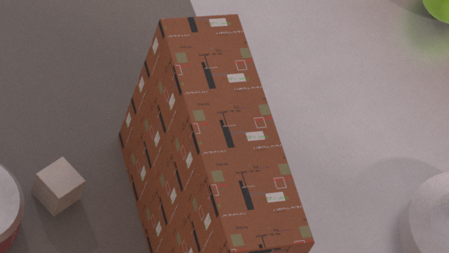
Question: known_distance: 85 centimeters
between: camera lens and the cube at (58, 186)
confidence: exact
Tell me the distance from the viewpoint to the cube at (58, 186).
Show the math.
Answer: Distance from the camera = 85.0 cm (your figure)
So the depth is 85.0 cm.
